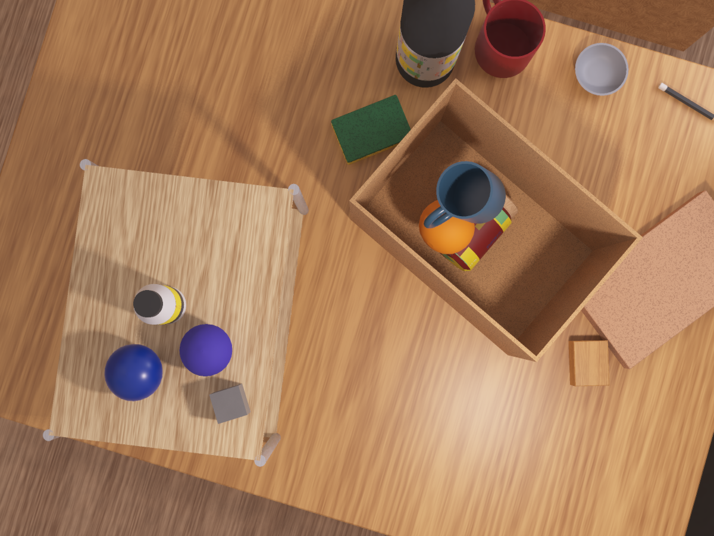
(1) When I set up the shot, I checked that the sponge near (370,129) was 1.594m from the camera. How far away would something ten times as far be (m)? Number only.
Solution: 15.94
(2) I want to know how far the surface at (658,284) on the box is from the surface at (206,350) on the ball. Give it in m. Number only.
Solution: 0.774
